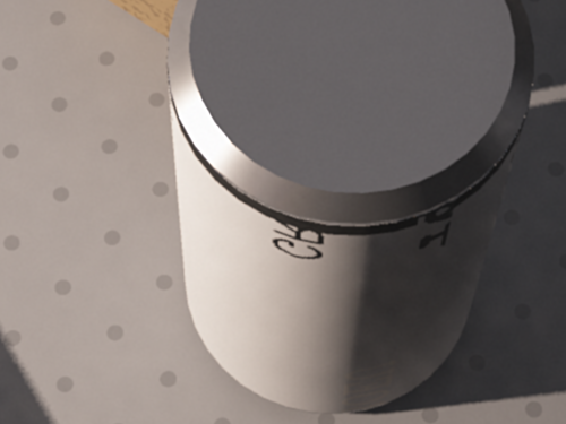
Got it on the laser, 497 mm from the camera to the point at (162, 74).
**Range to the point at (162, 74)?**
497 mm

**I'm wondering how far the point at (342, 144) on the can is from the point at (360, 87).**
11 mm

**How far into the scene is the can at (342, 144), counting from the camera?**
357 mm

